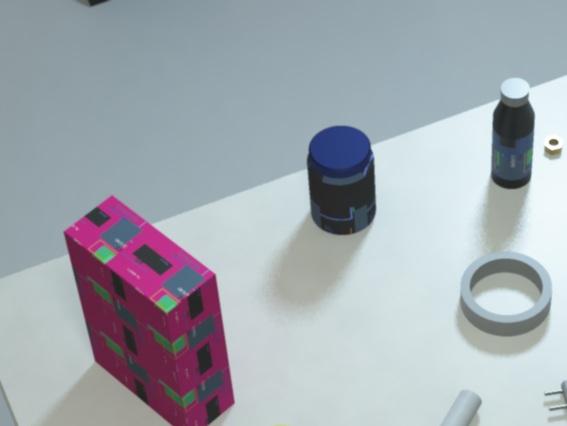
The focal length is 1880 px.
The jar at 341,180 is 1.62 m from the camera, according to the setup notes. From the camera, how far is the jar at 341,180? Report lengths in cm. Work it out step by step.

Depth ≈ 162.0 cm (given)
There's nothing to calculate: the depth is 162.0 cm.
